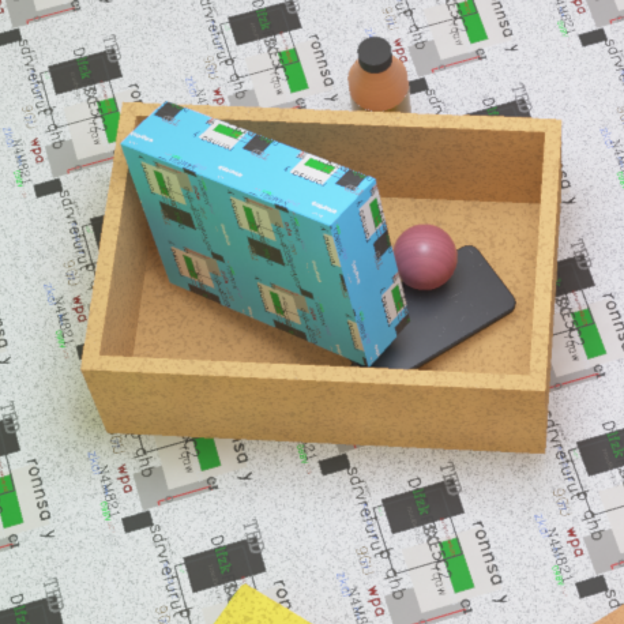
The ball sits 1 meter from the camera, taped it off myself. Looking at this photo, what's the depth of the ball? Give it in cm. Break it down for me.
Distance = 100.0 cm, as given
No estimate is needed, so the answer is 100.0 cm.
